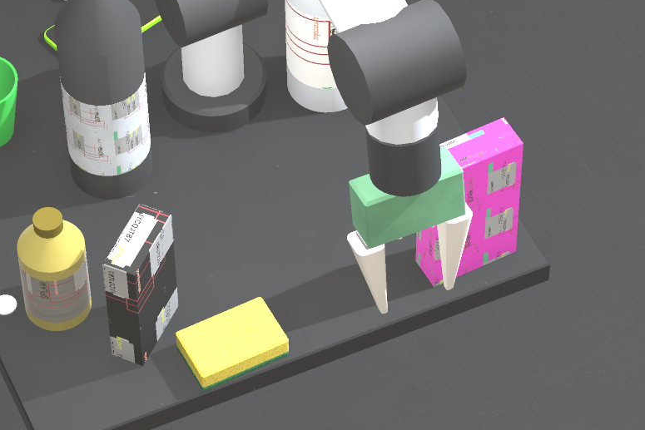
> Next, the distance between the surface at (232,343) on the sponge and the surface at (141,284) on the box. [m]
0.13 metres
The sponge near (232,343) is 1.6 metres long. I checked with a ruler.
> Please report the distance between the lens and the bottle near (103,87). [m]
3.04 metres
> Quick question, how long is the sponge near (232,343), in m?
1.6 metres can't be right. It looks like about 0.1 metres.
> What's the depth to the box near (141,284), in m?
2.95 metres
